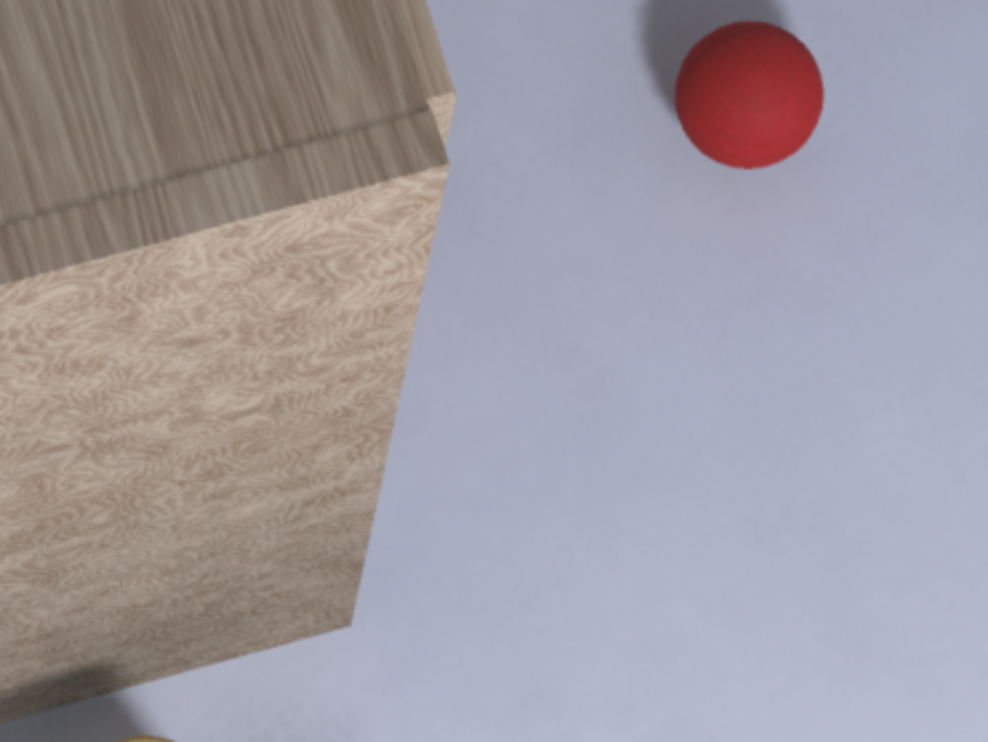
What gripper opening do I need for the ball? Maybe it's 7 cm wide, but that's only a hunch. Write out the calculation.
Distance ≈ 191.4 cm
Endpoints: (683, 128), (814, 62)
Apparent size = √((814 − 683)² + (128 − 62)²) = 147 px
Focal length ≈ 4290 px
Physical size = distance × apparent size ÷ focal length = 191.4 × 147 ÷ 4290 = 6.6 cm
